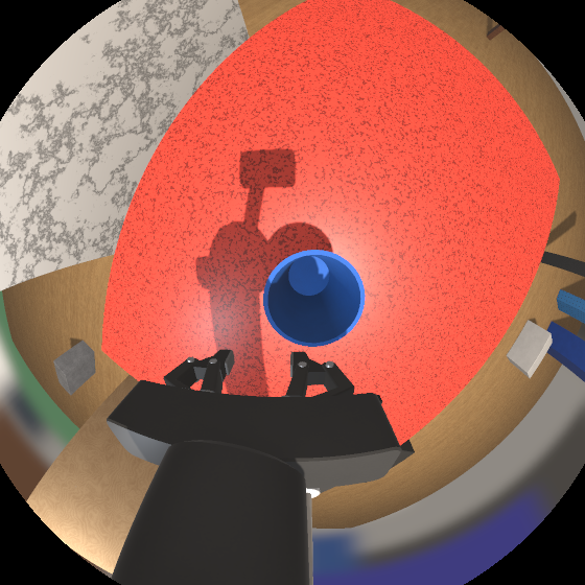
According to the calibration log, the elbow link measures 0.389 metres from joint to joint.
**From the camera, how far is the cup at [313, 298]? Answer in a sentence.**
The distance between the lens and the cup at [313, 298] is 0.202 metres.

